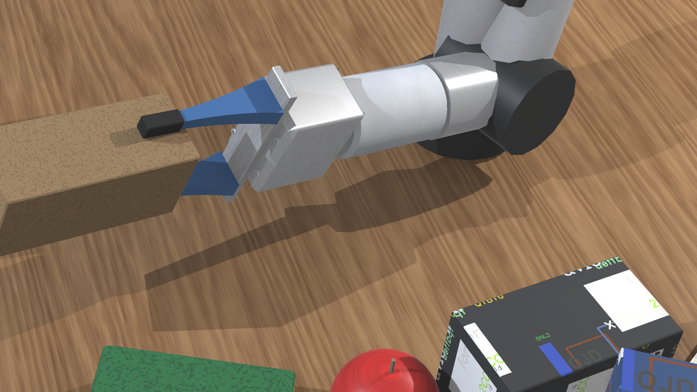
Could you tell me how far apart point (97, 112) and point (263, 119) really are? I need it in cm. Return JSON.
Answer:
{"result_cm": 9.6}
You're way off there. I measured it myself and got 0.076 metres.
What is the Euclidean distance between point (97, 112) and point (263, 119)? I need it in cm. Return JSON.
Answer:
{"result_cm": 7.6}
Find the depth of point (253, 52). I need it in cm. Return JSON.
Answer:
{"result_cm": 82.5}
